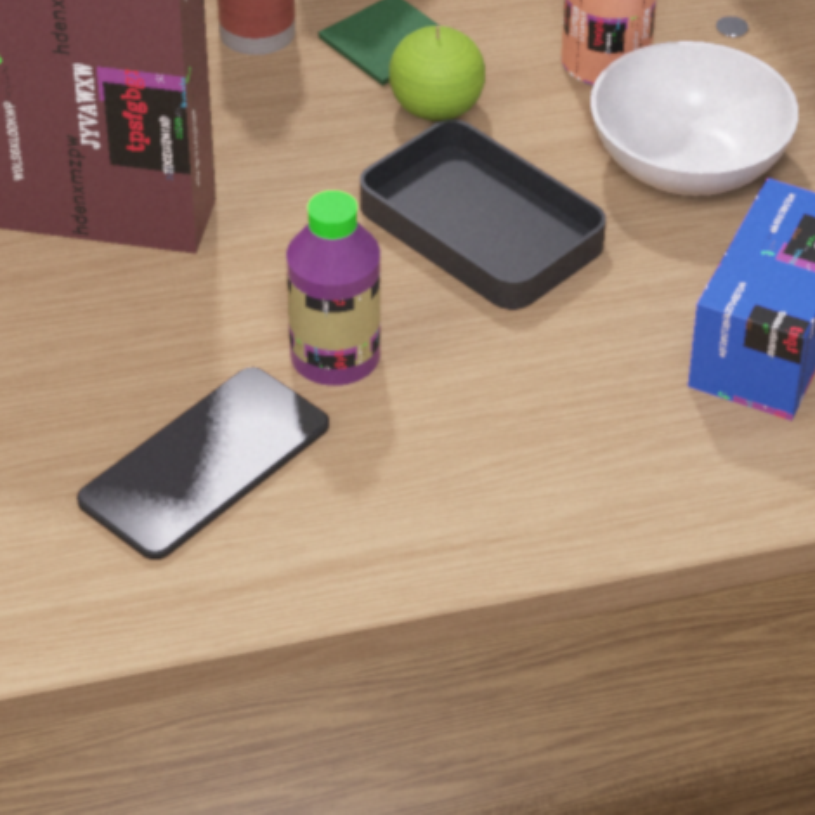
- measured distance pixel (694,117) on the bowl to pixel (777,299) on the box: 0.9 feet
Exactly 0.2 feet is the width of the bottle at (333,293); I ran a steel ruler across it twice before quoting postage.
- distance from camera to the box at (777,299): 5.6 feet
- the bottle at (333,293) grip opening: 0.2 feet
